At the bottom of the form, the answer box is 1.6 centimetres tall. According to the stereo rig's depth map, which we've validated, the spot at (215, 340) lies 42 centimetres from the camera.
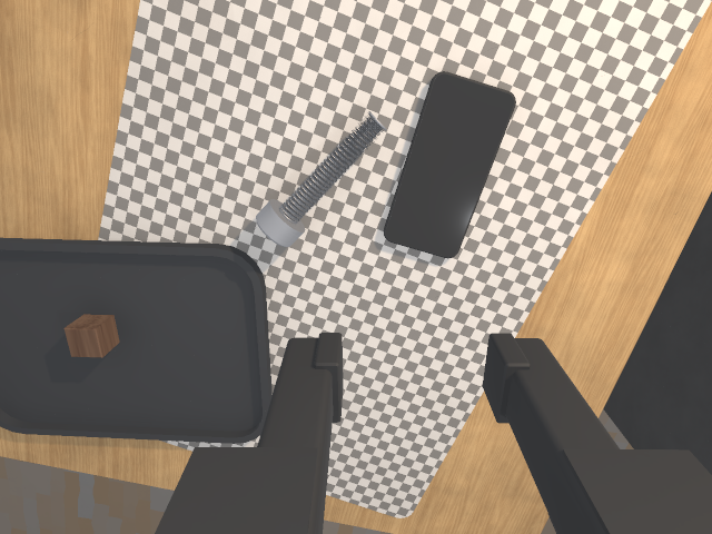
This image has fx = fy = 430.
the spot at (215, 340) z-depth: 42 centimetres
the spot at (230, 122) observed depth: 35.3 centimetres
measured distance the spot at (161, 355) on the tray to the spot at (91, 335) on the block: 6.6 centimetres
